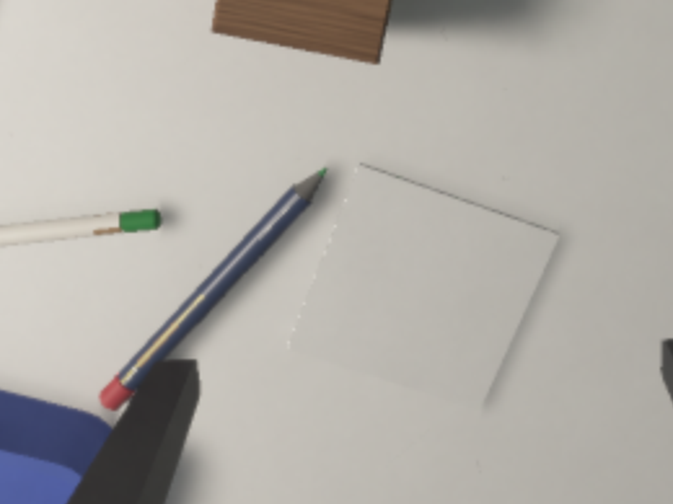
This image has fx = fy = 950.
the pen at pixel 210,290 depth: 37.9 cm
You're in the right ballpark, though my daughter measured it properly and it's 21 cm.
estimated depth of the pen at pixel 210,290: 21 cm
